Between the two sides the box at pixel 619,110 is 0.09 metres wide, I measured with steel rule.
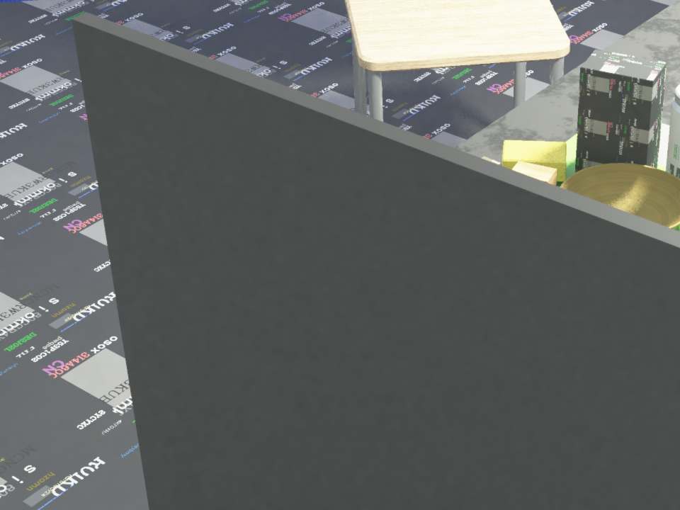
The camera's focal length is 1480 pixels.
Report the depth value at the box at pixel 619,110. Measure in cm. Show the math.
True size ≈ 9.0 cm (given)
Endpoints: (578, 110), (661, 116)
Size in the image = √((661 - 578)² + (116 - 110)²) = 83 px
Depth = focal length × true size / size in the image = 1480 × 9.0 / 83 = 160.5 cm
